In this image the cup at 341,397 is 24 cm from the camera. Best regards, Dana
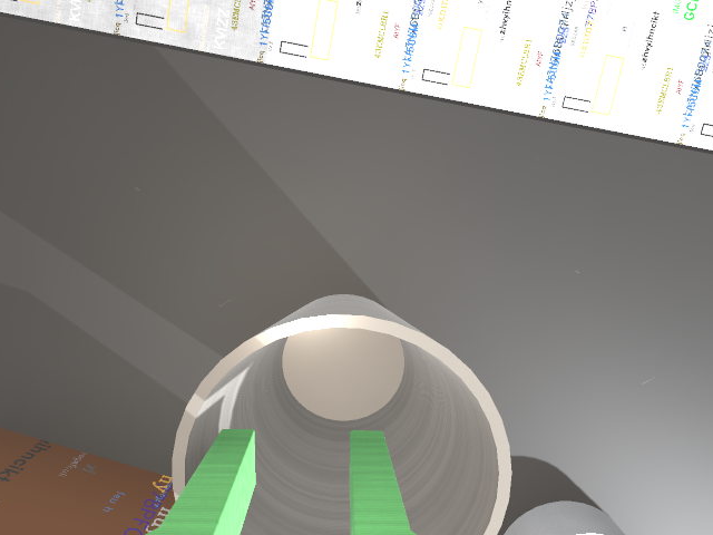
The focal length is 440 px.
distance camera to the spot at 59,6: 112.2 cm
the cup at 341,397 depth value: 24 cm
